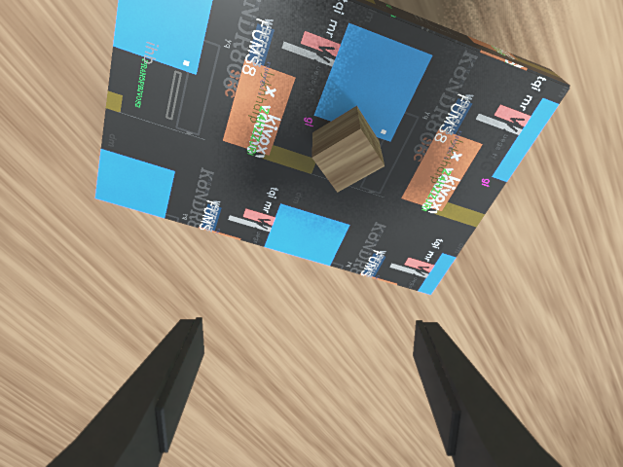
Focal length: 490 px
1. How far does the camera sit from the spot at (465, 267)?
13.6 inches, roughly.
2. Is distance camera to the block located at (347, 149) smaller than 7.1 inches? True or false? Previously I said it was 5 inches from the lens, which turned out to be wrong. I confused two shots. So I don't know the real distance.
False.
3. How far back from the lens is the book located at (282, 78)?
I'd estimate 9.6 inches.
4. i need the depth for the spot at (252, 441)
Around 18.7 inches.
